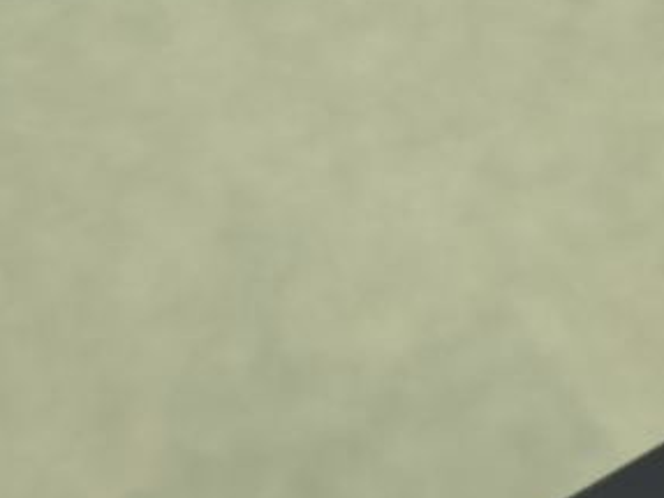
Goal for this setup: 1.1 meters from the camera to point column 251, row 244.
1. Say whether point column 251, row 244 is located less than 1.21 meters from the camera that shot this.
nope
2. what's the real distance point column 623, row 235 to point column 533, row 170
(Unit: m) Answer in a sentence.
It comes to 0.13 meters.
